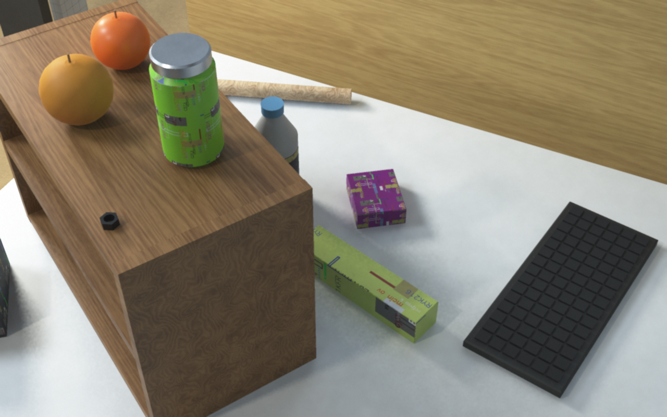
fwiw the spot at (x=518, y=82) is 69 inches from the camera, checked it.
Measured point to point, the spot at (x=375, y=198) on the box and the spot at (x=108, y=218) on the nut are 23 inches apart.
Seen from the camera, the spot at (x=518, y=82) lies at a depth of 69 inches.
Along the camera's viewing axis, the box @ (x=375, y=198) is 61 inches out.
